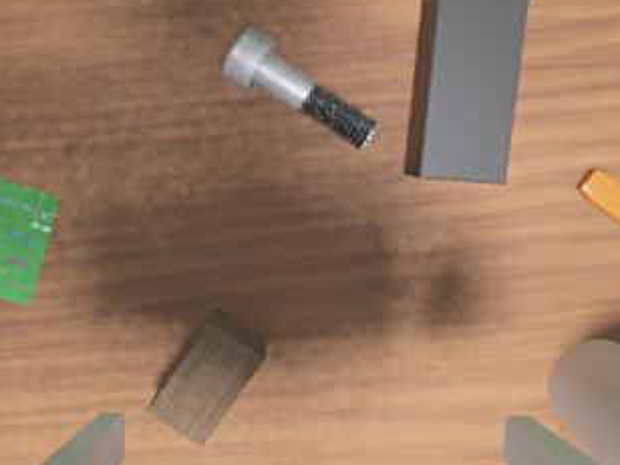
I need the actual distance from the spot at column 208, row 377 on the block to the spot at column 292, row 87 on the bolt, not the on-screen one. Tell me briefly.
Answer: 5.1 inches
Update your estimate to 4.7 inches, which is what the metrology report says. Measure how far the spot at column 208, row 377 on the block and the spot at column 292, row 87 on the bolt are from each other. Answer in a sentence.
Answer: It comes to 4.7 inches.
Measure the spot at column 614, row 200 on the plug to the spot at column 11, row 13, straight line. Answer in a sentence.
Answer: I get 10.3 inches.
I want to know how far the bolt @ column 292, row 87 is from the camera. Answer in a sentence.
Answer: That's 8.4 inches.
